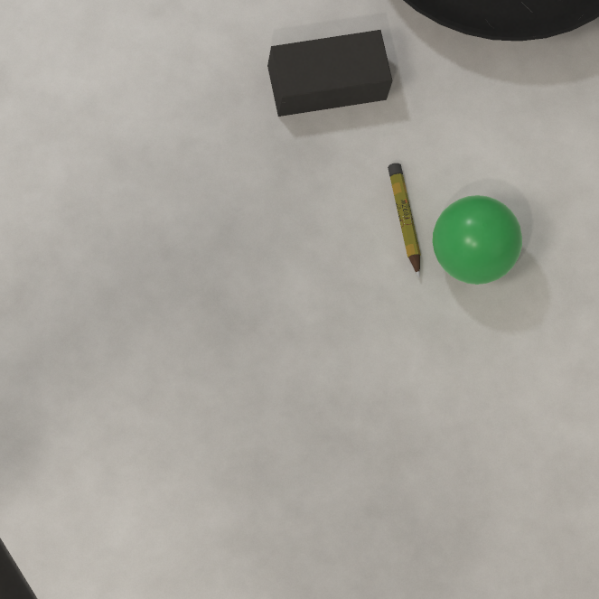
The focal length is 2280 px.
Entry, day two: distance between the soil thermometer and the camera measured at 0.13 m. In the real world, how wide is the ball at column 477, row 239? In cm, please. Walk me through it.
Depth ≈ 169.3 cm
Endpoints: (433, 239), (521, 239)
Size in the image = 521 − 433 = 88 px
True size = depth × size in the image / focal length = 169.3 × 88 / 2280 = 6.5 cm
